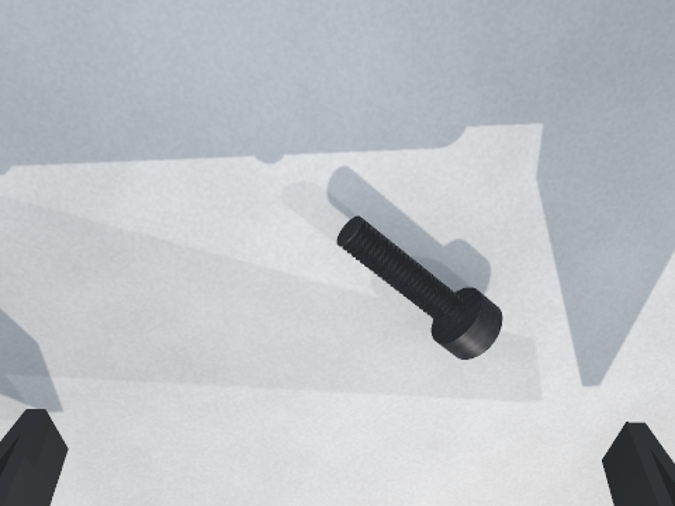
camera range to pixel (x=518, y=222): 10.4 centimetres
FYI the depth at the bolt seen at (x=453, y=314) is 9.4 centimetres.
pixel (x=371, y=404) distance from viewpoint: 11.2 centimetres
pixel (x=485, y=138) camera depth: 8.9 centimetres
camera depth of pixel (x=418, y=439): 11.7 centimetres
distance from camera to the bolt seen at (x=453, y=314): 9.4 centimetres
